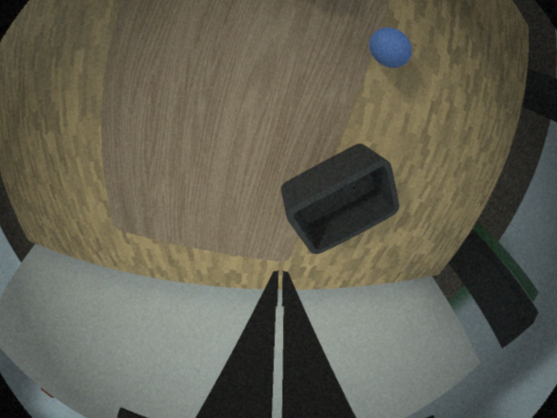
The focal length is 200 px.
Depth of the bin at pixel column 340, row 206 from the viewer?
Approximately 25 cm.
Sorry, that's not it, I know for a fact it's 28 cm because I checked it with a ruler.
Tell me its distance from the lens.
28 cm.
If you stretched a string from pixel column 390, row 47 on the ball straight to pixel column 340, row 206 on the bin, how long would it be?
Approximately 21.5 cm.
